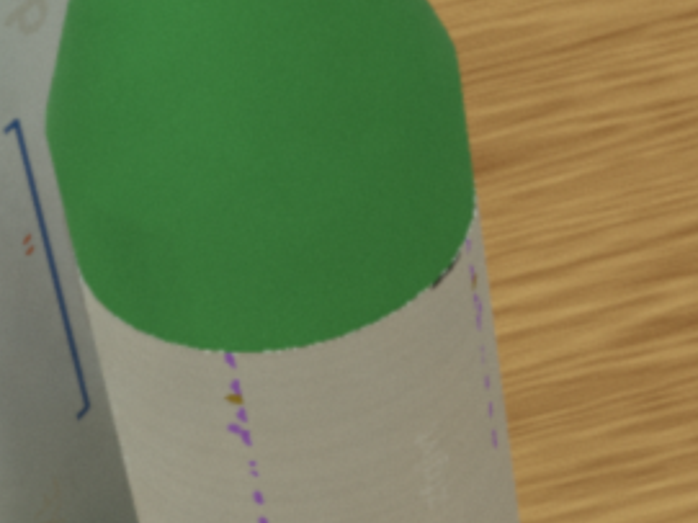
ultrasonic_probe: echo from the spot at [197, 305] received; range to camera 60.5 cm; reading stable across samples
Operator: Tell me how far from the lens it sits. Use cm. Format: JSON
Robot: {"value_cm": 60.5}
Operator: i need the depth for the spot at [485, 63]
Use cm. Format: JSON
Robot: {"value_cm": 91.1}
